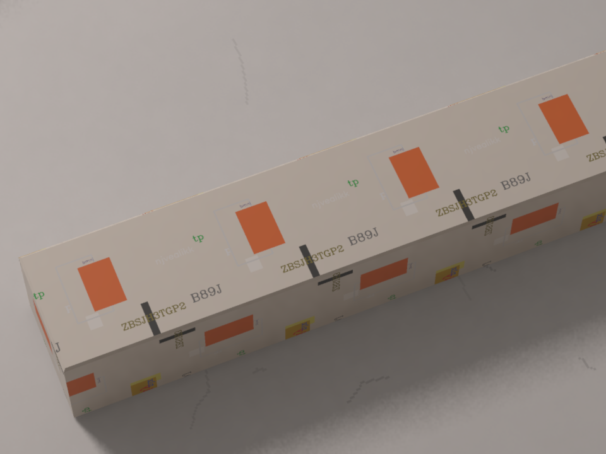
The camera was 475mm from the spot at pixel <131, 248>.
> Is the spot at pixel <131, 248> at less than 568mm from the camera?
Yes
